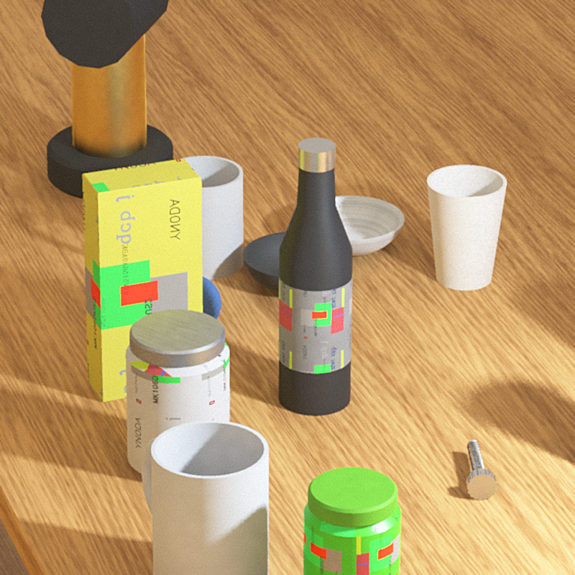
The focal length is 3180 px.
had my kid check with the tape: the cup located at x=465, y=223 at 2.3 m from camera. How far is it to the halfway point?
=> 1.15 m
